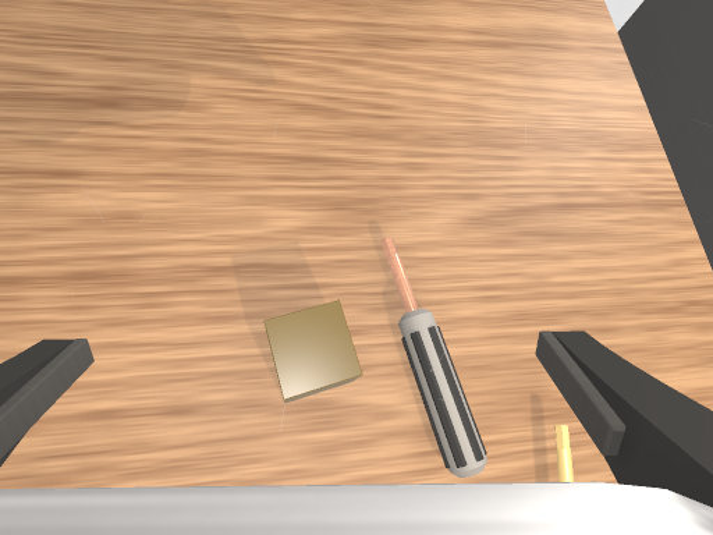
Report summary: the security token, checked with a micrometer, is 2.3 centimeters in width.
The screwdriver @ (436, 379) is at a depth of 18 centimeters.
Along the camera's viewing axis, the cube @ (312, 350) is 16 centimeters out.
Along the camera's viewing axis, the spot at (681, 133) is 54 centimeters out.
